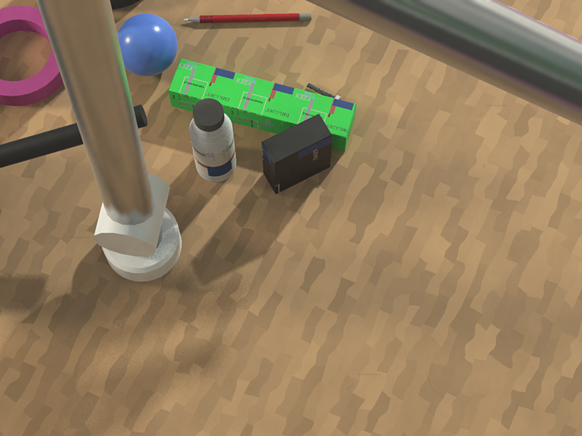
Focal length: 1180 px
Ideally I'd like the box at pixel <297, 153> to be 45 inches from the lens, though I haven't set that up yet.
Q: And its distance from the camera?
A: Approximately 46 inches
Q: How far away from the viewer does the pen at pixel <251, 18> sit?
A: Approximately 51.4 inches
